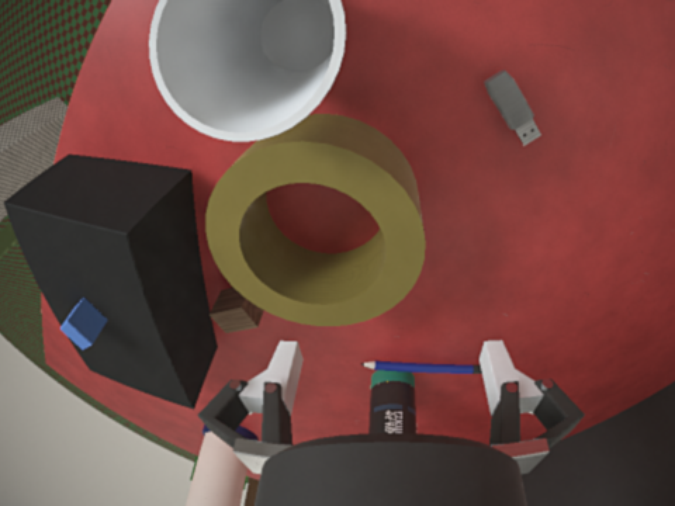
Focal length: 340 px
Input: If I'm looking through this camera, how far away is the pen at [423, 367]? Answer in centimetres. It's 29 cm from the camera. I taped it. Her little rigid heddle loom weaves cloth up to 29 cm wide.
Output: 29 cm
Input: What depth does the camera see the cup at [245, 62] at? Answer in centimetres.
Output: 14 cm
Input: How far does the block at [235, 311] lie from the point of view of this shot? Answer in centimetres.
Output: 24 cm
